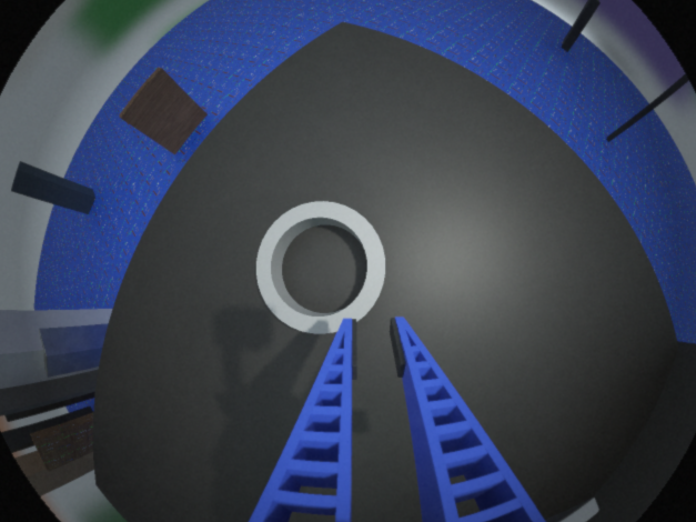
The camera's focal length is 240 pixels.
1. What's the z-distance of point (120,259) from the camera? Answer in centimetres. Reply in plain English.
The camera sees point (120,259) at a depth of 120.7 centimetres.
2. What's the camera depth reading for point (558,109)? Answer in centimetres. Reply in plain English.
The camera is separated from point (558,109) by 96.9 centimetres.
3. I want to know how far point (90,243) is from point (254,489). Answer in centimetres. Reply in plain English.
The straight-line distance between point (90,243) and point (254,489) is 256.7 centimetres.
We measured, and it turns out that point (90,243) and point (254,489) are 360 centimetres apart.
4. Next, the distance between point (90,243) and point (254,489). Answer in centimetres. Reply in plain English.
Taking depth into account, point (90,243) and point (254,489) are 360 centimetres apart.
